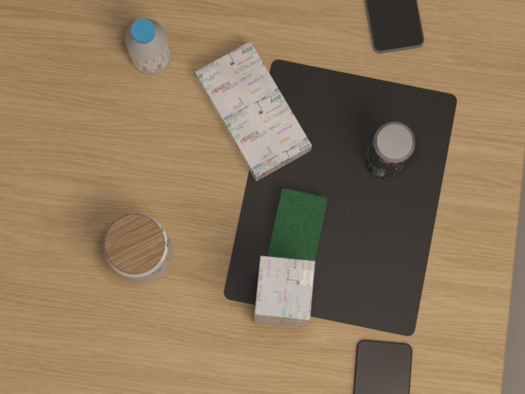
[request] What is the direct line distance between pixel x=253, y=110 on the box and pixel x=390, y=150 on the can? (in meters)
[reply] Looks like 0.21m.
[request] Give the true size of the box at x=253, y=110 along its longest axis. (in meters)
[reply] Around 0.17m, longest side.
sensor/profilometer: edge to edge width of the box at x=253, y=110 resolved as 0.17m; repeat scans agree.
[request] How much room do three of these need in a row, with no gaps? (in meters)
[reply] That comes to 0.51m.
